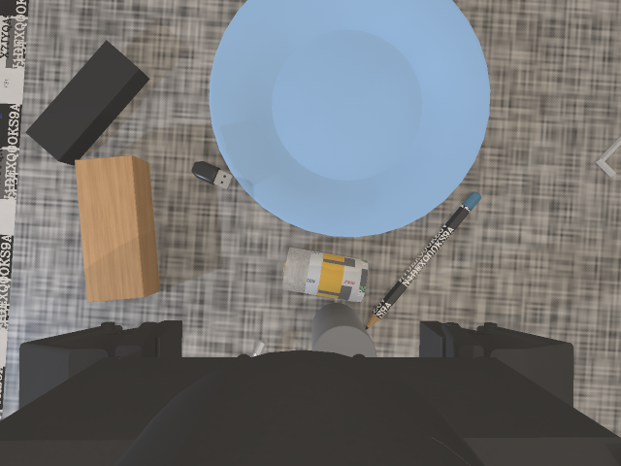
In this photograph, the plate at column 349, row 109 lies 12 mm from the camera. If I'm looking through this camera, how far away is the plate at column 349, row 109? Roughly 286 mm. The 12 mm figure must have the wrong number or unit.
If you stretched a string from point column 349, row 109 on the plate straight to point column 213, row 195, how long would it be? 131 mm
